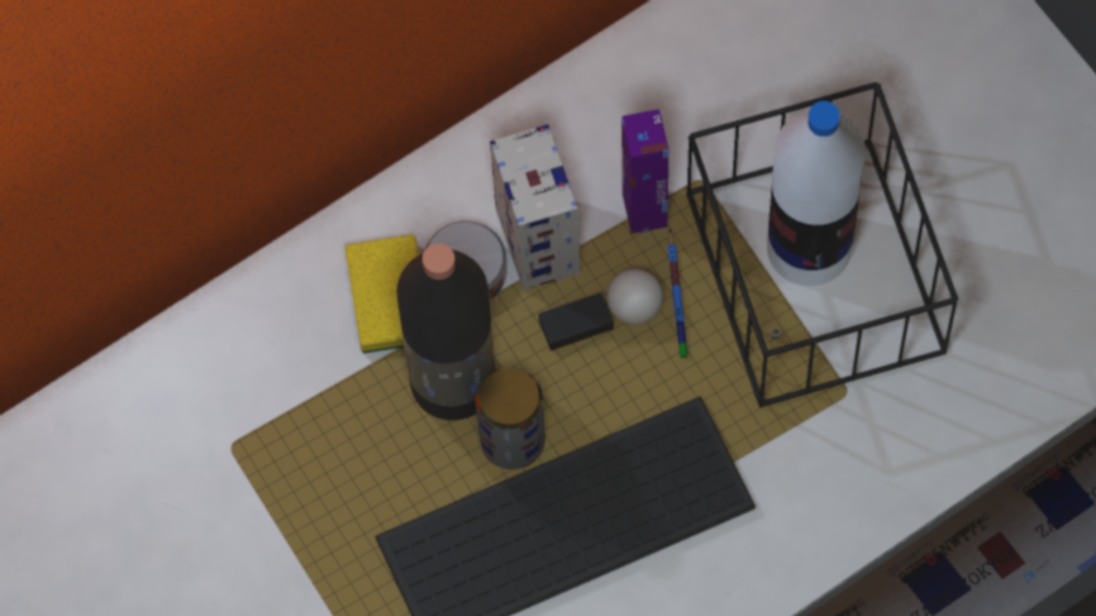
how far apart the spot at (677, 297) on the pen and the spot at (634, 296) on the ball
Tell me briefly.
Looks like 0.07 metres.
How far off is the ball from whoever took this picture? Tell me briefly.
Approximately 3.75 metres.
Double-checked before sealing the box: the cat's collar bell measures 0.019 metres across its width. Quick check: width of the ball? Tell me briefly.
About 0.05 metres.
